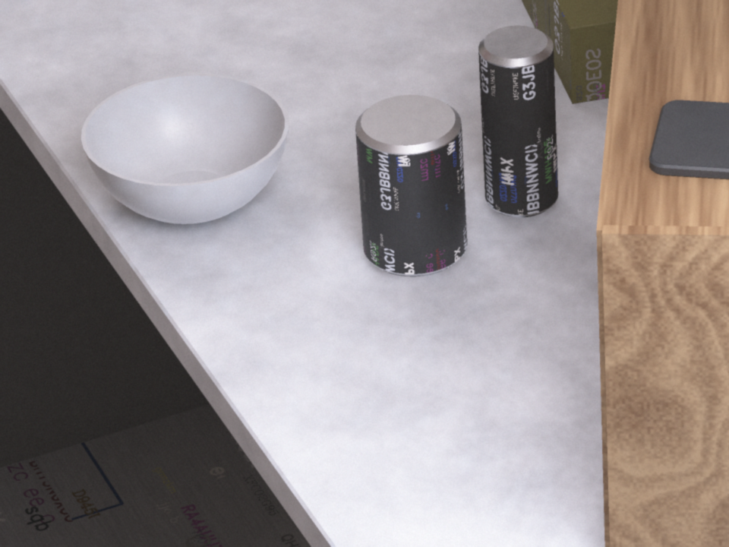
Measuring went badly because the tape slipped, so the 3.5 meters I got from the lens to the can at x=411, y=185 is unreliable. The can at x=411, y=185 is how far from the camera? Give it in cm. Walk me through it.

Real span ≈ 7.3 cm
Edge pixels: (359, 188), (464, 183)
Apparent span = √((464 - 359)² + (188 - 183)²) = 105 px
Focal length ≈ 3960 px
Depth = focal length × real span / apparent span = 3960 × 7.3 / 105 = 275.3 cm
